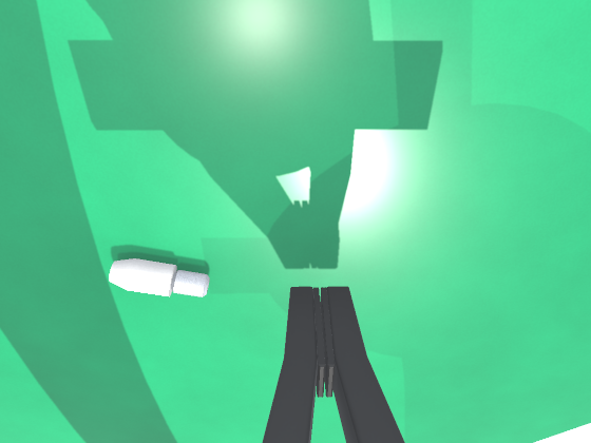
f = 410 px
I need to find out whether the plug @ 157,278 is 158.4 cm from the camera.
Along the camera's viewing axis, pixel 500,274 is 17.1 cm out.
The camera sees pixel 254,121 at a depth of 13.1 cm.
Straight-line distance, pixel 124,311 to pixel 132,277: 3.6 cm.
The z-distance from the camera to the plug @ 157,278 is 15.6 cm.
